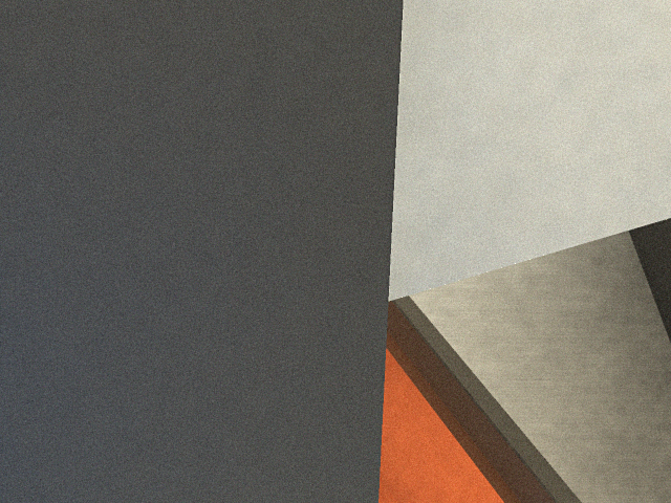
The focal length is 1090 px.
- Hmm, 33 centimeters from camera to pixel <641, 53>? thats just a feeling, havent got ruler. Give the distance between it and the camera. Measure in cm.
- 36.2 centimeters.
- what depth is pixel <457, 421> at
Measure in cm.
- 61.7 centimeters.
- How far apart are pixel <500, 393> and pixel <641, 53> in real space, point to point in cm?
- 49.7 centimeters.
